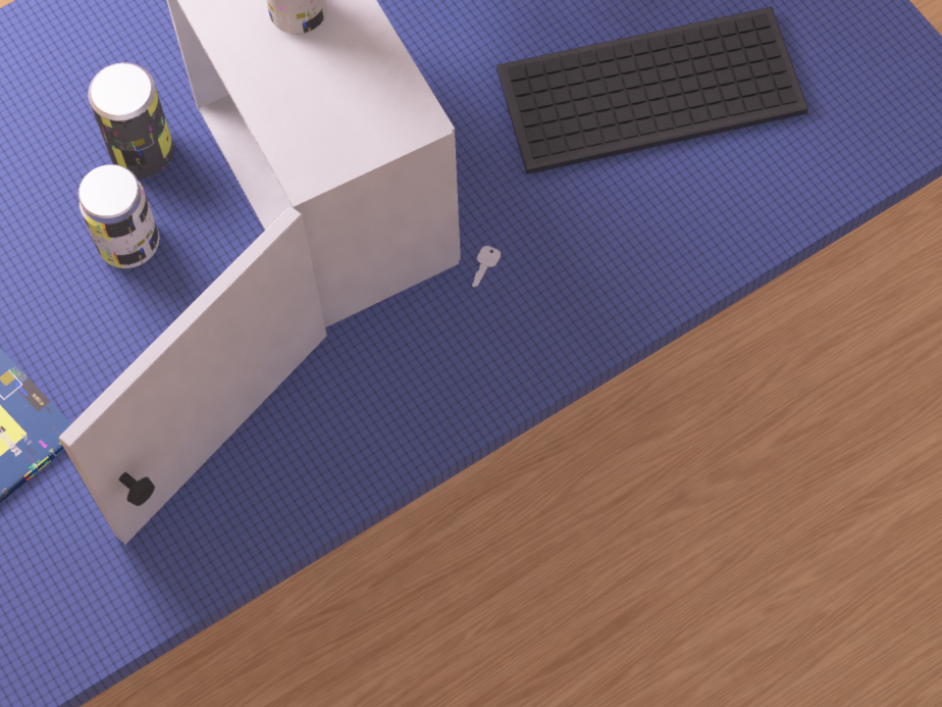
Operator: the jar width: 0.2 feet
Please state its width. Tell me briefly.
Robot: 0.2 feet wide.
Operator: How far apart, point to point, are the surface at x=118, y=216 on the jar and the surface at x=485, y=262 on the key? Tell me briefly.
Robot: 1.2 feet
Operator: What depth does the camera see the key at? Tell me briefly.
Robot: Depth: 6.2 feet.
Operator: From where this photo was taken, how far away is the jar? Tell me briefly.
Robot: That's 5.9 feet.
